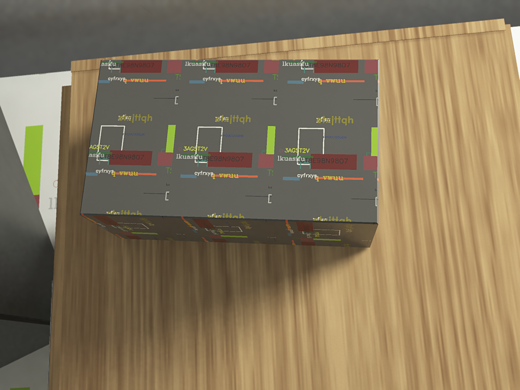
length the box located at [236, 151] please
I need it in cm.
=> 15.6 centimetres
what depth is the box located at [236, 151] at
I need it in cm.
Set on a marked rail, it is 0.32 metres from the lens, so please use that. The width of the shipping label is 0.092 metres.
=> 32 centimetres
